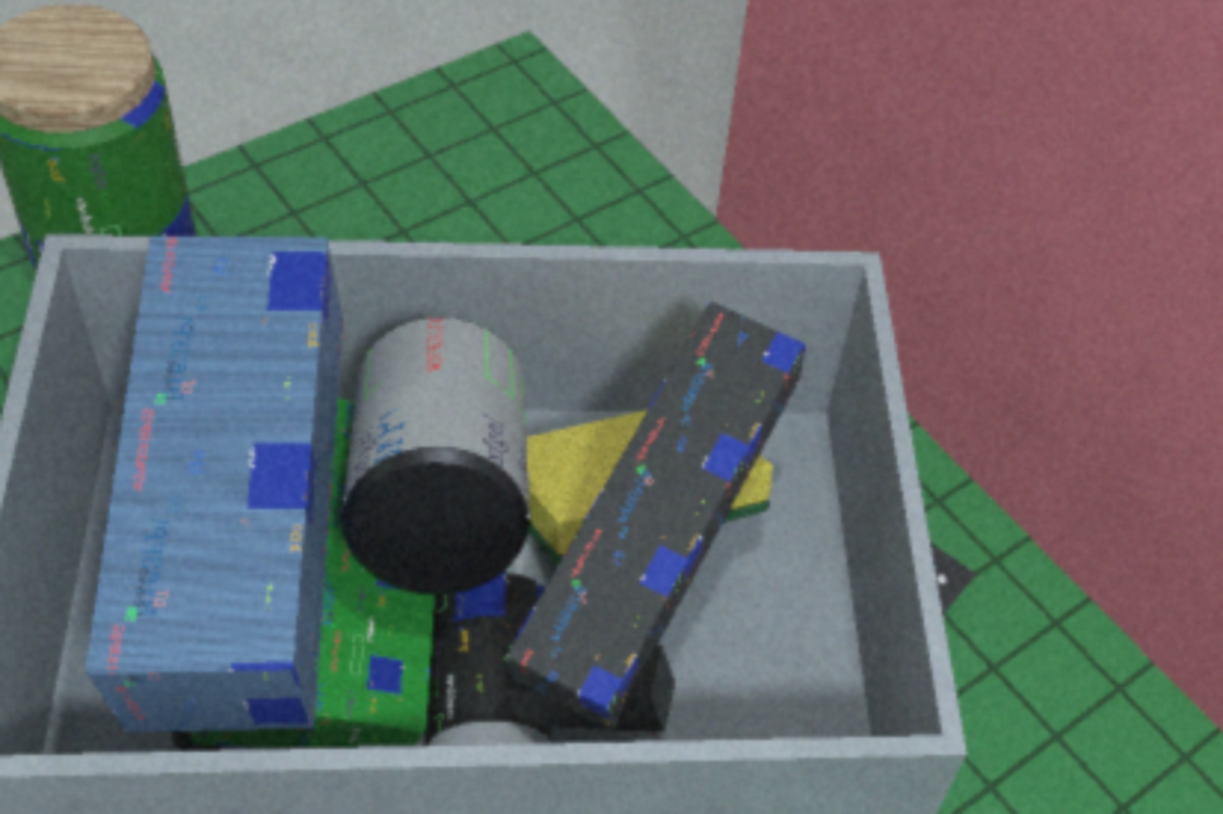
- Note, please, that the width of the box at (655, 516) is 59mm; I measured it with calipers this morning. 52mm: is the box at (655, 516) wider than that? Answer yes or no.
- Yes.
